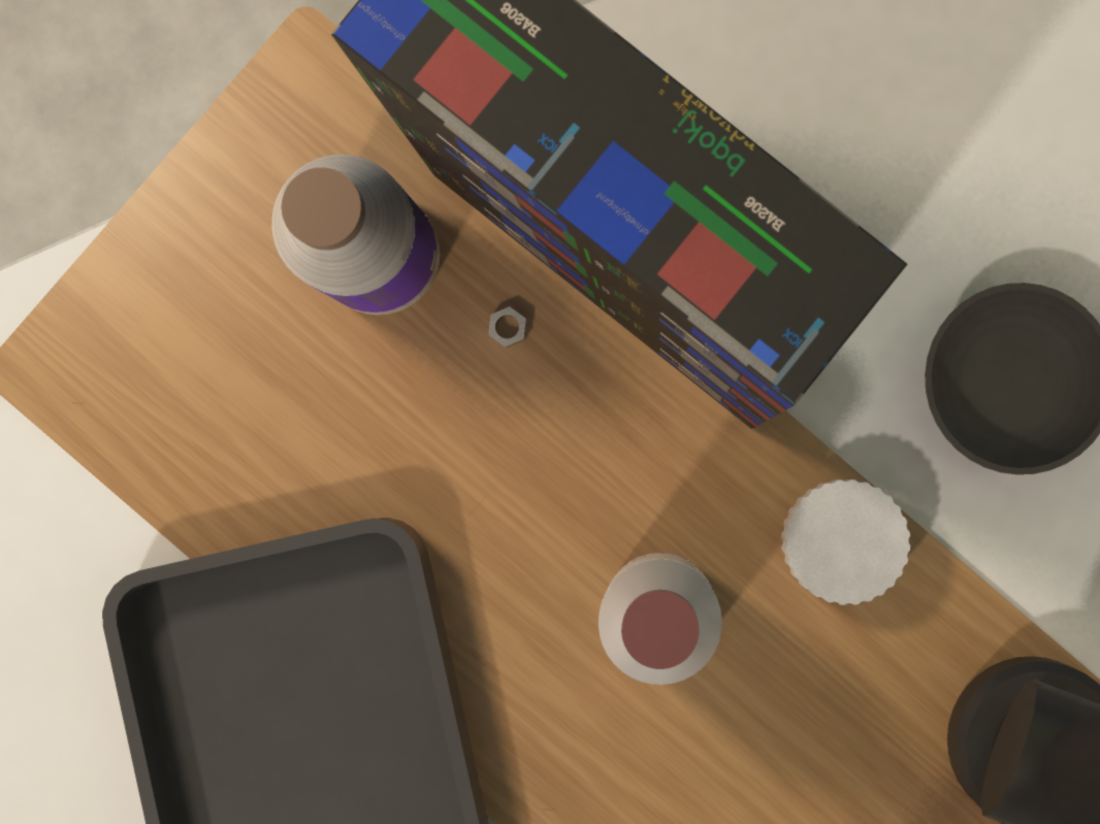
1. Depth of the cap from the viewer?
about 0.93 m
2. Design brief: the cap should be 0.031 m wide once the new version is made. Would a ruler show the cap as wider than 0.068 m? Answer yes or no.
no
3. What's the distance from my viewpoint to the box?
about 0.655 m
